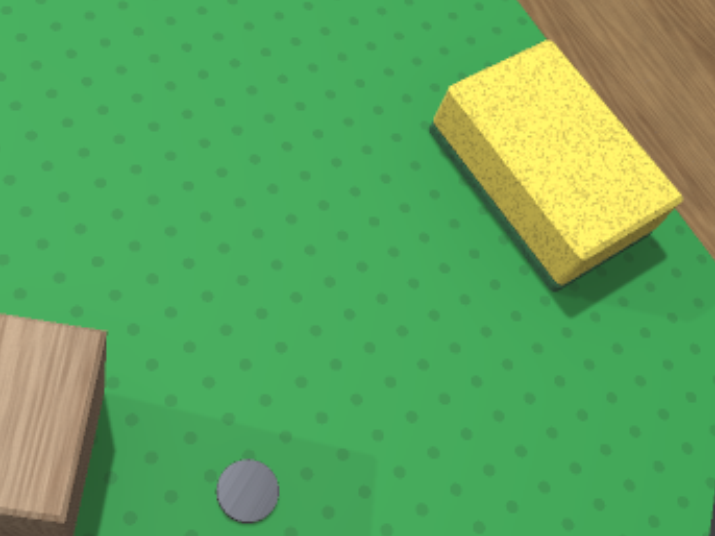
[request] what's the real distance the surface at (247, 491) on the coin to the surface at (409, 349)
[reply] 8 centimeters
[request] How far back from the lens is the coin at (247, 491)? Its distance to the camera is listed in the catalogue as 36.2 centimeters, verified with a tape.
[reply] 36.2 centimeters
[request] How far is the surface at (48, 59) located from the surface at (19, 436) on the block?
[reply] 17.8 centimeters
